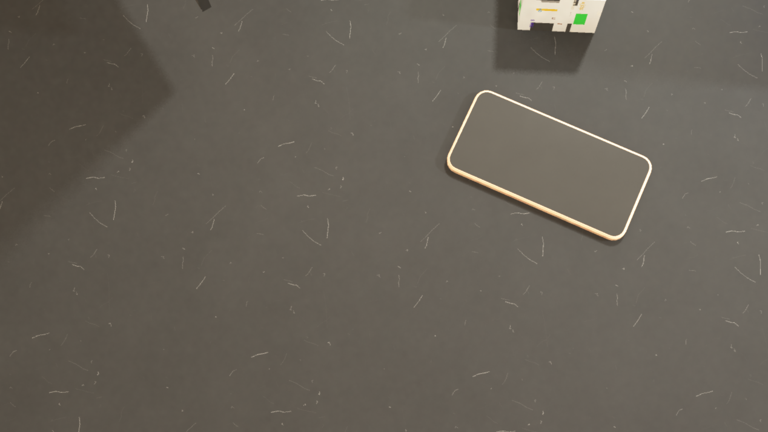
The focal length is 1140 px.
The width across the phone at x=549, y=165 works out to 77 millimeters.
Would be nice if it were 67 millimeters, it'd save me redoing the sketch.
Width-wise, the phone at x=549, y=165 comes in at 77 millimeters.
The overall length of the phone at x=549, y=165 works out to 158 millimeters.
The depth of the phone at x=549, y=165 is 944 millimeters.
